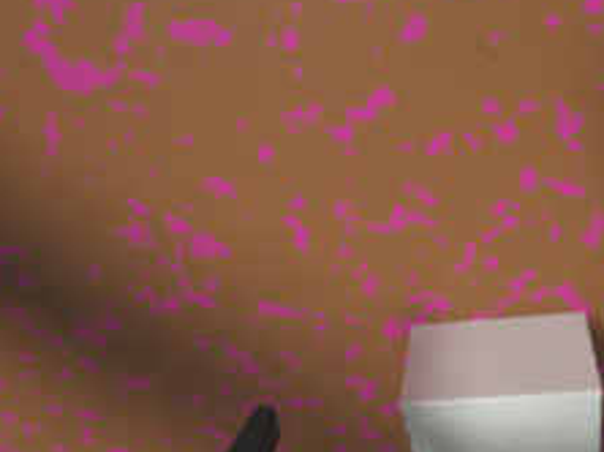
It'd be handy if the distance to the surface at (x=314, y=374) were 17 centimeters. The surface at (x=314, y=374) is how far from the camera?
roughly 23.1 centimeters
